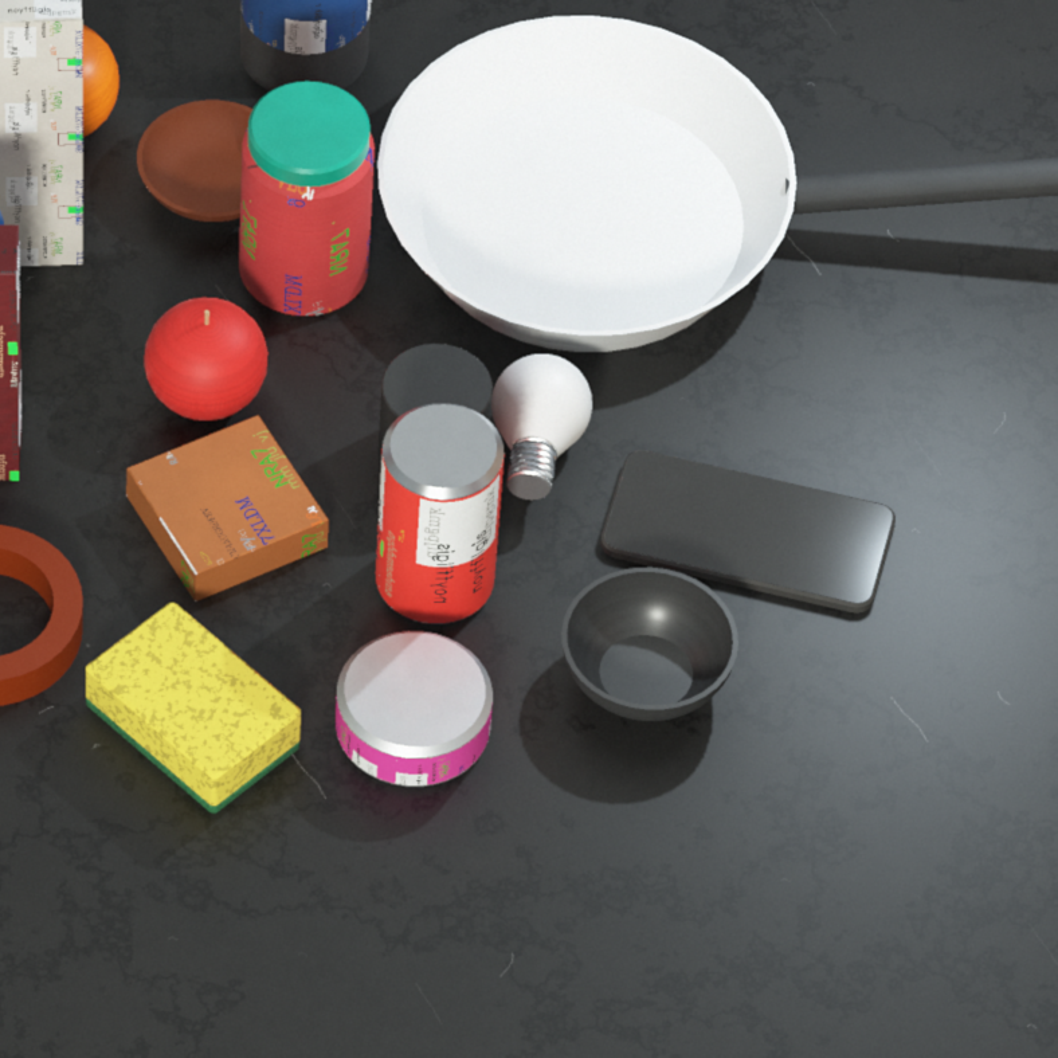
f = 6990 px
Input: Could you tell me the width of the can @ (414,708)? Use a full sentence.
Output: For the can @ (414,708), the width is 0.08 metres.
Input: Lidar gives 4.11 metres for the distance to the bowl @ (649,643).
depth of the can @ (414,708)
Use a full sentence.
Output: Relative to the camera, the can @ (414,708) sits at a depth of 4.04 metres.
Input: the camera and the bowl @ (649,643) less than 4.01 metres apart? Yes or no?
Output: No
